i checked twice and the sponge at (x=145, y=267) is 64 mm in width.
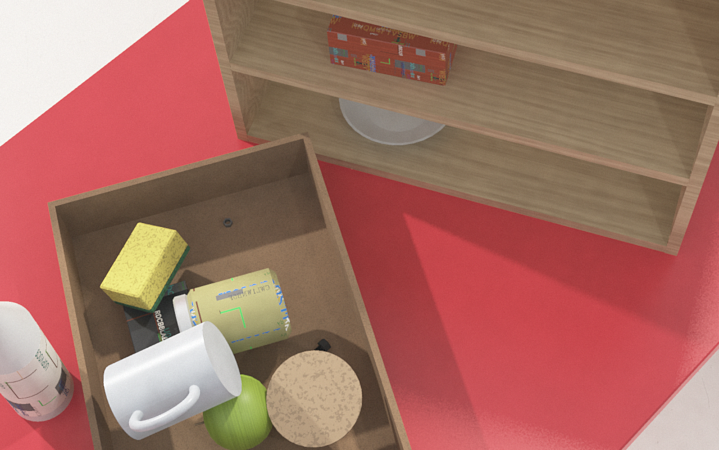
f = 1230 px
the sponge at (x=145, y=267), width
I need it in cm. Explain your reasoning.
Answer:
True size = 6.4 cm, as given
There's nothing to calculate: the width is 6.4 cm.
